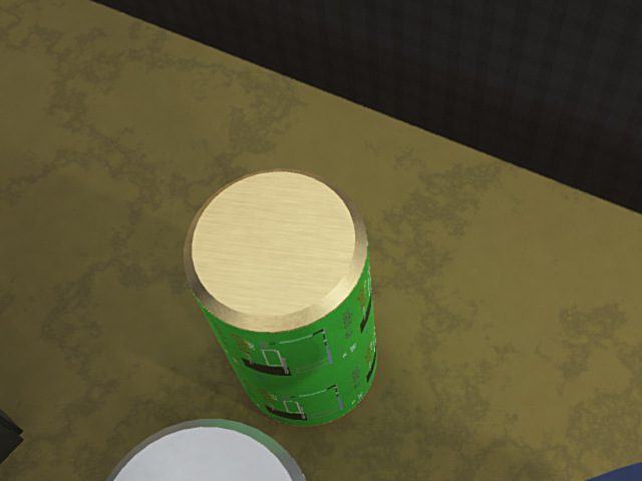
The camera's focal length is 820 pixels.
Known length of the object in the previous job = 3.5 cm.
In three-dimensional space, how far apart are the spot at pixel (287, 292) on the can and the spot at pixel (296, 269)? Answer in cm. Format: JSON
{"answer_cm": 0.9}
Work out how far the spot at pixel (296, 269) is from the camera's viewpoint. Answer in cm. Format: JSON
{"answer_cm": 28.2}
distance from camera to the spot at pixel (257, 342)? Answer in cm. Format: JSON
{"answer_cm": 28.6}
